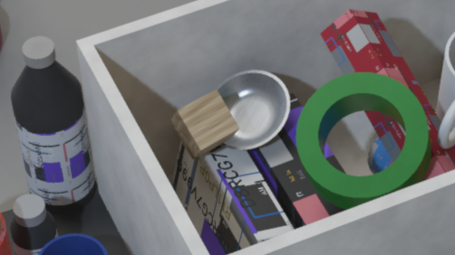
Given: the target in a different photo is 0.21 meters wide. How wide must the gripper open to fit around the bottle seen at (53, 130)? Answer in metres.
0.07 meters.

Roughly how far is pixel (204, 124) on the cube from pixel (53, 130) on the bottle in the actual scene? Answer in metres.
0.15 meters.

